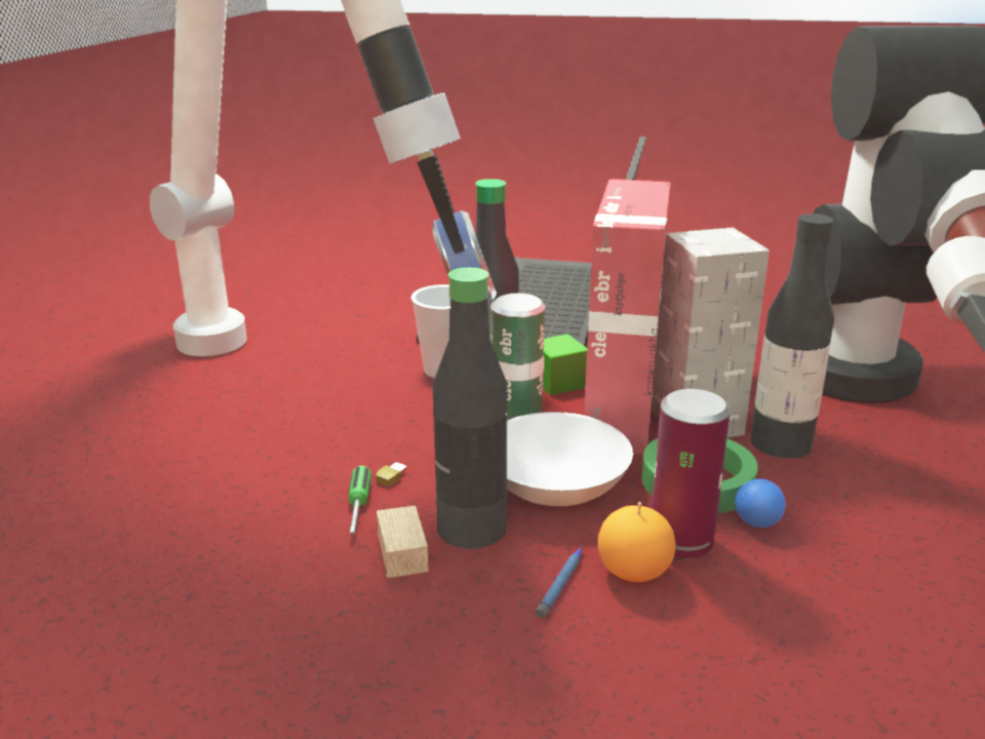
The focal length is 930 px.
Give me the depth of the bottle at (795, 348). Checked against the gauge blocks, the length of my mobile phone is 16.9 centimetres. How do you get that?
True size ~ 23.6 cm
Endpoints: (780, 457), (815, 213)
Size in the image = sqrt((815 - 780)**2 + (457 - 213)**2) = 246 px
Distance = focal length * true size / size in the image = 930 * 23.6 / 246 = 89.2 cm
